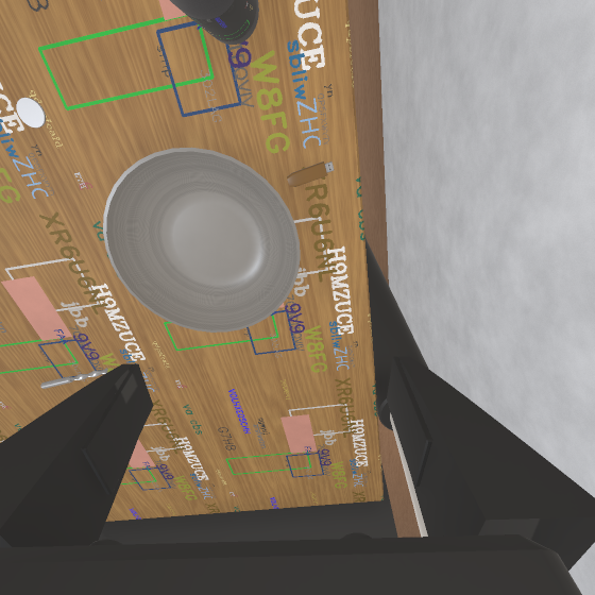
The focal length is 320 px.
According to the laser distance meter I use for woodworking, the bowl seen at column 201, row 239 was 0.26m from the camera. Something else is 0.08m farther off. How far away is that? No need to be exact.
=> 0.34m
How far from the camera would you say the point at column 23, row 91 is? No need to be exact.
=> 0.21m
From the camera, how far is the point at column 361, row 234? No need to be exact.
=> 0.26m
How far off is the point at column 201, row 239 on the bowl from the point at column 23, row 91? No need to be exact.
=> 0.14m
